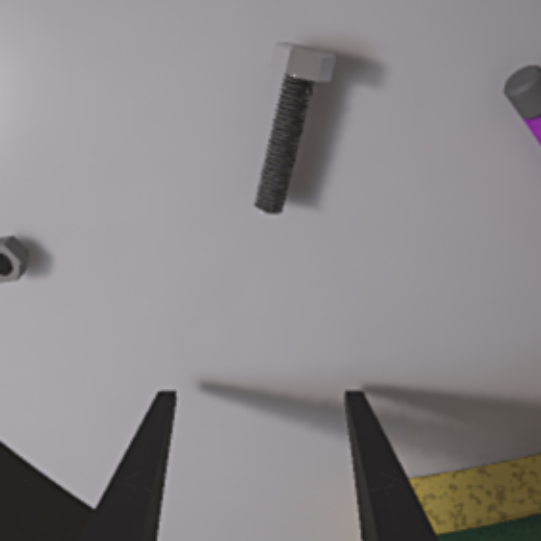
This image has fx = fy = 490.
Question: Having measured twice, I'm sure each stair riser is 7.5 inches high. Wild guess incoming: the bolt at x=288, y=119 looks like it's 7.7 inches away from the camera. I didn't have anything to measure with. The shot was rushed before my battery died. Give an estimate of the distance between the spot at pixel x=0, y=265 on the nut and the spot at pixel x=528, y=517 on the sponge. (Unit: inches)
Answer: about 8.3 inches

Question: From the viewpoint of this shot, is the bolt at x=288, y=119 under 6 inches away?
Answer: yes

